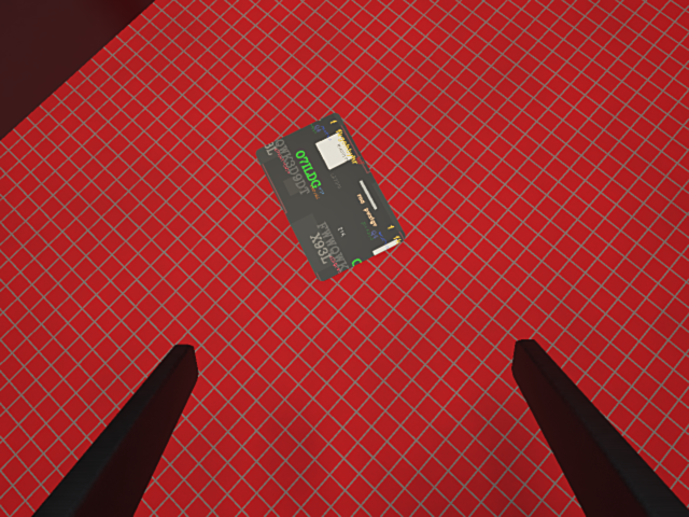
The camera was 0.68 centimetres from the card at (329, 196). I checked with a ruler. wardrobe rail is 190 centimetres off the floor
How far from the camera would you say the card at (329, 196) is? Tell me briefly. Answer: I think there's been a mix-up: it looks like 23.9 centimetres, not 0.68 centimetres.
